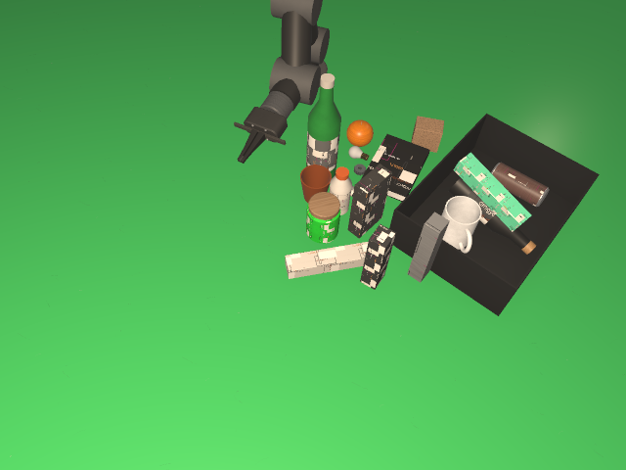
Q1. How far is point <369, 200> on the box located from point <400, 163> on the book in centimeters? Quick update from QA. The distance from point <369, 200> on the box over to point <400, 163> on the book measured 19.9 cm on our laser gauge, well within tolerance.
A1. 19.9 cm

